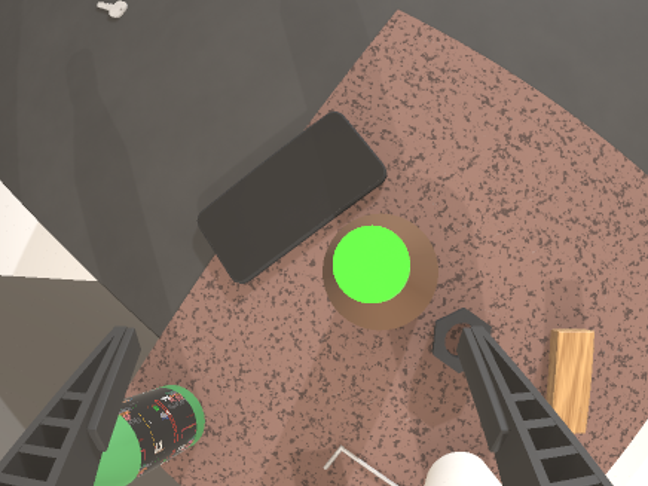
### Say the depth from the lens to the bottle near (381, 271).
Close to 6.8 inches.

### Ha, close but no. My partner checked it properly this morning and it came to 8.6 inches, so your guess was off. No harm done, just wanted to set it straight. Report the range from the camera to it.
No need to estimate: it's 8.6 inches.

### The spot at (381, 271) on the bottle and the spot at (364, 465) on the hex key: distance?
It comes to 10.3 inches.

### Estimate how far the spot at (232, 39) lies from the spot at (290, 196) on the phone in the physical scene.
I get 8.3 inches.

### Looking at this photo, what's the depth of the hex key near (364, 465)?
15.4 inches from the camera.

